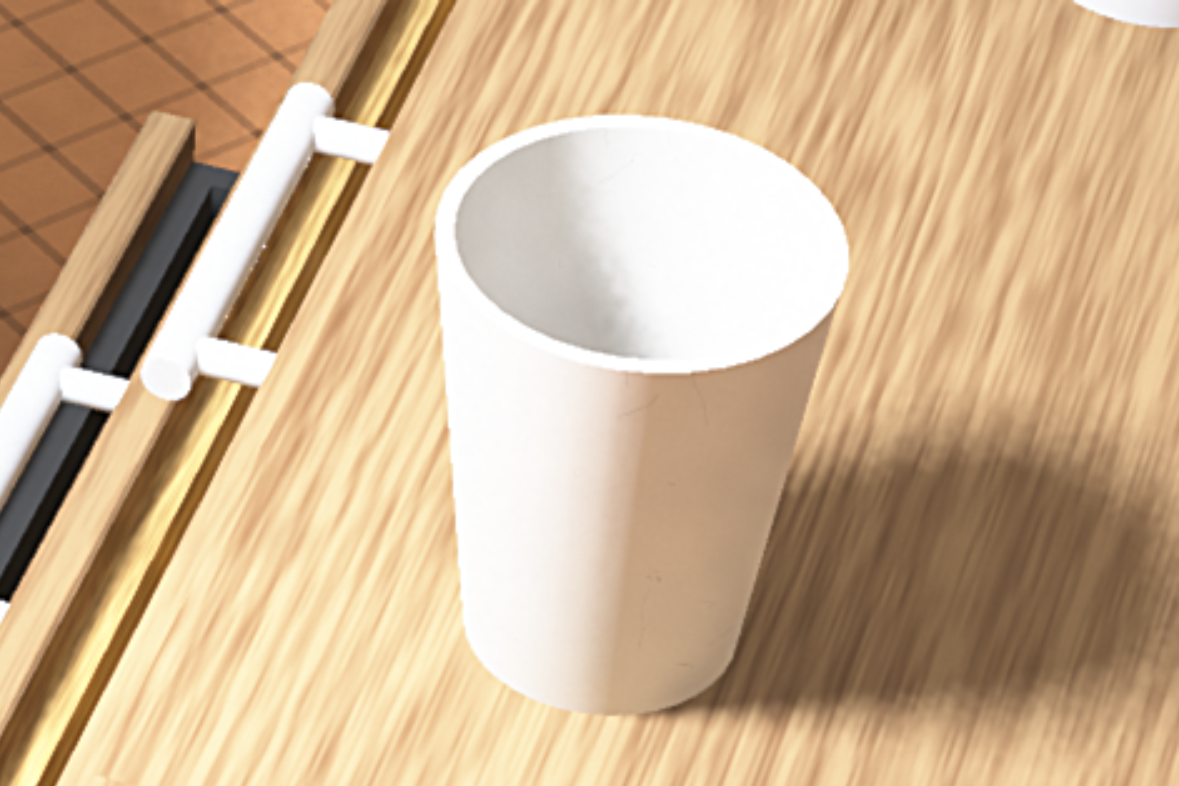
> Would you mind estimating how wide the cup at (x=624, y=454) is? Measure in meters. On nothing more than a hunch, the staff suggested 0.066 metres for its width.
0.065 metres
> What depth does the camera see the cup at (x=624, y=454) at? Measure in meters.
1.117 metres
